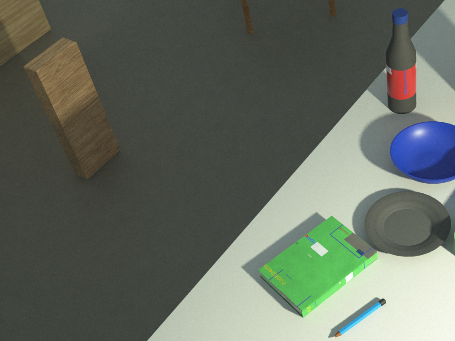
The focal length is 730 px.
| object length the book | 17.7 centimetres |
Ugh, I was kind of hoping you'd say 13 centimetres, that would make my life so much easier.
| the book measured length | 17.7 centimetres |
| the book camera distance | 125.8 centimetres |
